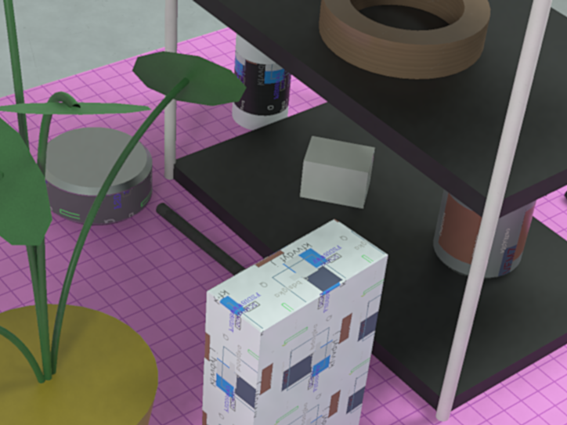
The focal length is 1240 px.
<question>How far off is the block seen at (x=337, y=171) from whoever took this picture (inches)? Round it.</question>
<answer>37</answer>
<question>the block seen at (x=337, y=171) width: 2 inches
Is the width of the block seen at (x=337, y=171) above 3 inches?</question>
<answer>no</answer>
